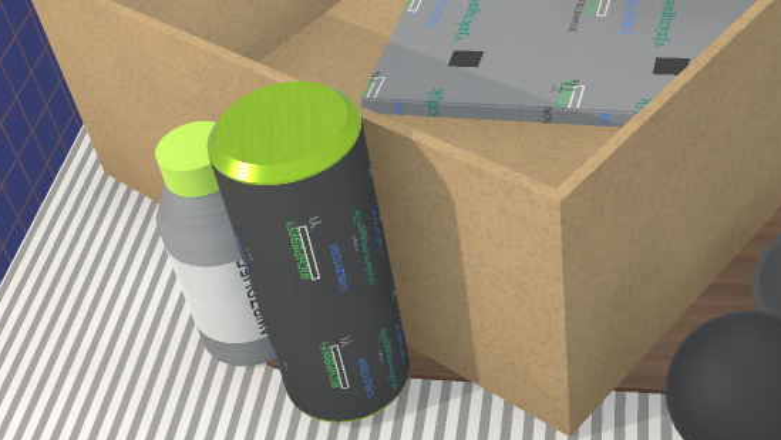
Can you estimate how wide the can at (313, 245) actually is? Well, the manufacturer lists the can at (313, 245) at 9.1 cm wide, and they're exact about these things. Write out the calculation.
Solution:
True span ~ 9.1 cm (given)
No estimate is needed, so the answer is 9.1 cm.
